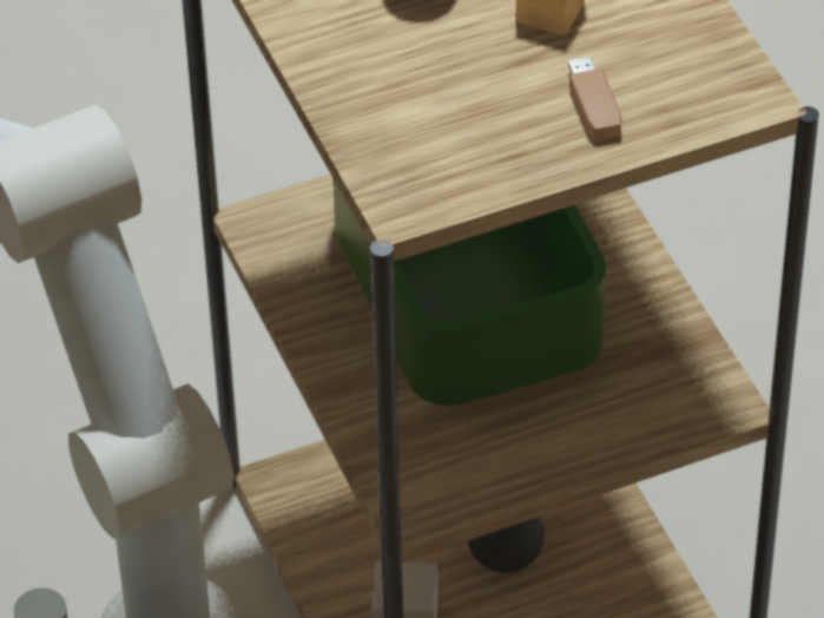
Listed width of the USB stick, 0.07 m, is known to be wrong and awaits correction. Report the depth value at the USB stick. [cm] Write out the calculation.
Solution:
True size ≈ 2.0 cm
Edge pixels: (576, 105), (611, 91)
Apparent size = sqrt((611 - 576)^2 + (105 - 91)^2) = 38 px
Focal length ≈ 3400 px
Distance = focal length * true size / apparent size = 3400 * 2.0 / 38 = 178.9 cm
